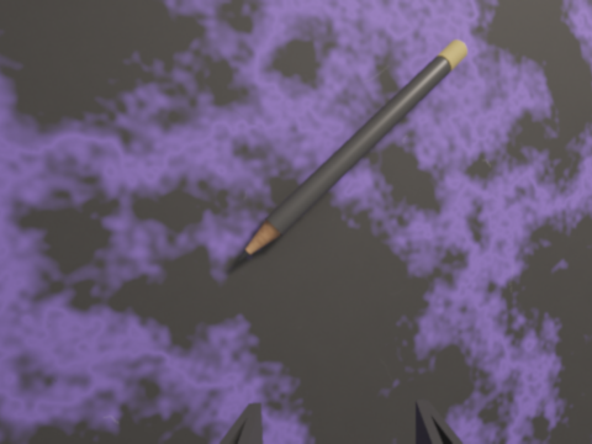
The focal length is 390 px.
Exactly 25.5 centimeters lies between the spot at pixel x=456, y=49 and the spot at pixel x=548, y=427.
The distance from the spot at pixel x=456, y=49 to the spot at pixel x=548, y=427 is 25.5 centimeters.
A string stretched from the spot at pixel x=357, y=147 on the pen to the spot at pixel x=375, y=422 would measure 15.5 centimeters.
